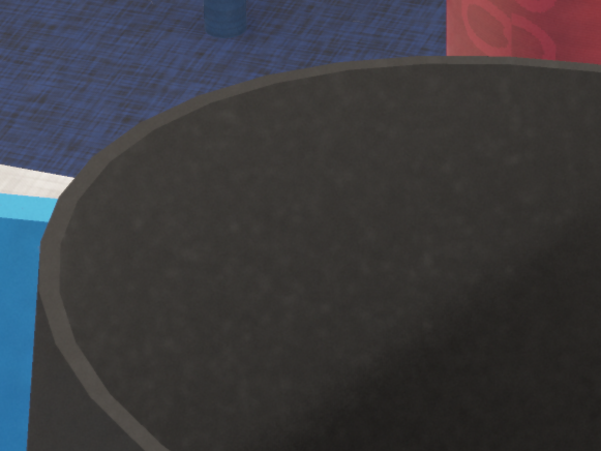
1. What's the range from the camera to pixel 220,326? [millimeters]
645 mm.
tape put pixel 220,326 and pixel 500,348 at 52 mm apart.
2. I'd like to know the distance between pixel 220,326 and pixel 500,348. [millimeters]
52 mm.
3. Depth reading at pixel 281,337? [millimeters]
623 mm.
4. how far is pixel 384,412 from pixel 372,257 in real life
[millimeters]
30 mm.
